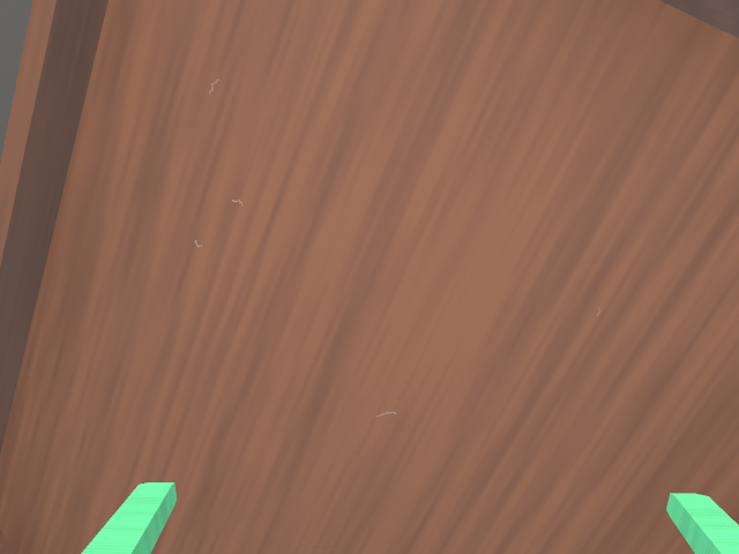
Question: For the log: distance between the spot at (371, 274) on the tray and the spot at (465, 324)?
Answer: about 1.1 inches

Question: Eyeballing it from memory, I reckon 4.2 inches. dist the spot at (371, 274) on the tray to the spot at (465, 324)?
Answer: about 1.1 inches

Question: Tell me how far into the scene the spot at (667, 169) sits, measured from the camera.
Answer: about 4.6 inches

